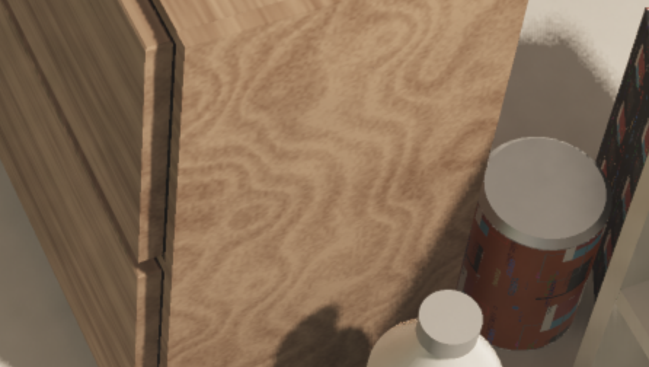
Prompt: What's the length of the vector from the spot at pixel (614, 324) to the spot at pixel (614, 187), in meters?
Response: 0.148 meters

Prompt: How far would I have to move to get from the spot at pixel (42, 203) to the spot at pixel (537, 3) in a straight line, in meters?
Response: 0.369 meters

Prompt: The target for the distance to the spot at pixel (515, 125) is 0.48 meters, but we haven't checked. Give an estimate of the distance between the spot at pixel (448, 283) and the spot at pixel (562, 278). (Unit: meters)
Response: 0.063 meters

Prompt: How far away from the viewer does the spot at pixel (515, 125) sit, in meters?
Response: 1.272 meters

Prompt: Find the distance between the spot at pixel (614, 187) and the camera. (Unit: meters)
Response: 1.165 meters

